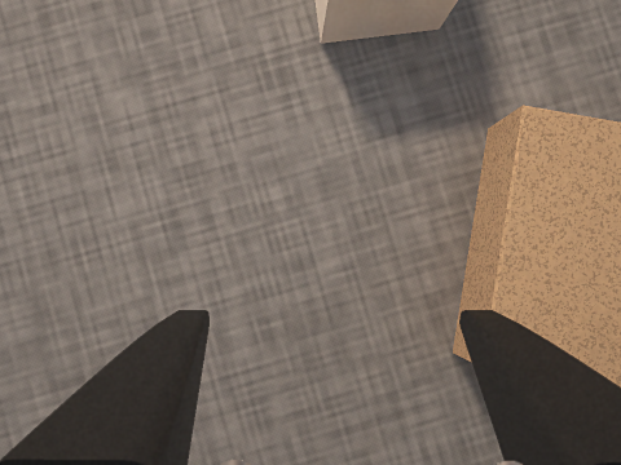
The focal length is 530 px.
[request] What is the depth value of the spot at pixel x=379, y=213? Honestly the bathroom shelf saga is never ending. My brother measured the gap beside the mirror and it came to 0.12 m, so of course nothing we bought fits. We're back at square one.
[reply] The range from the camera to the spot at pixel x=379, y=213 is 0.19 m.
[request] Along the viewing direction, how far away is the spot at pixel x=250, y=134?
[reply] The range from the camera to the spot at pixel x=250, y=134 is 0.19 m.
